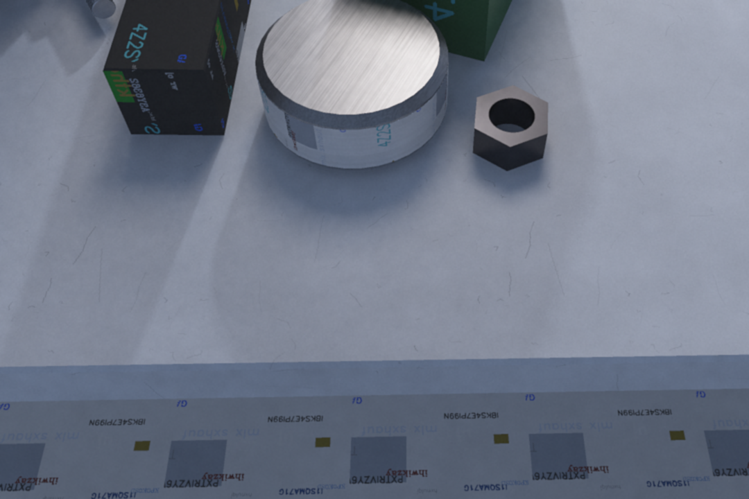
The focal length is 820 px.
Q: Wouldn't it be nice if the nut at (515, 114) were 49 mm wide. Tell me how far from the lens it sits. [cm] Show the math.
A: Actual size ≈ 3.2 cm
Edges: (474, 125), (547, 131)
Size in pixels = √((547 − 474)² + (131 − 125)²) = 73 px
Distance from the camera = focal length × actual size ÷ size in pixels = 820 × 3.2 ÷ 73 = 35.9 cm
